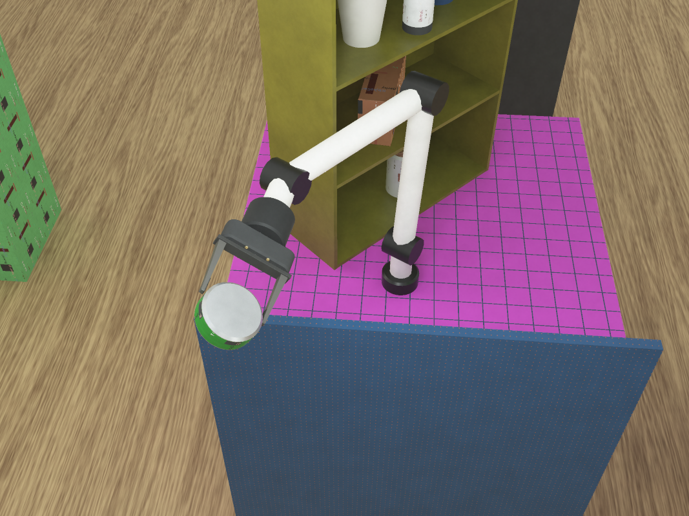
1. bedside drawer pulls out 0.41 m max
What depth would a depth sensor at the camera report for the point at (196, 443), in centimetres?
226.4 cm
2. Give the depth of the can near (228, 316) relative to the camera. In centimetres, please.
100.2 cm
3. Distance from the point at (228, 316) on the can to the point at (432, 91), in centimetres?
48.2 cm
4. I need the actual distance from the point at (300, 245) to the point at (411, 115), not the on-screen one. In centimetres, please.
46.3 cm
